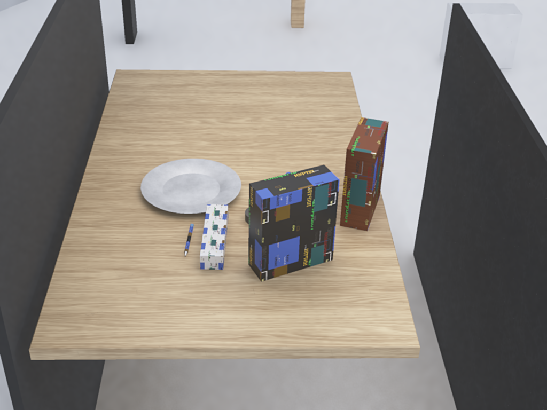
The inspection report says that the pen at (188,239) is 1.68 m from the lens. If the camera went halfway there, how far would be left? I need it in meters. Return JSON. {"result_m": 0.84}
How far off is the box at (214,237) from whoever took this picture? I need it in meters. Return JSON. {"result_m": 1.64}
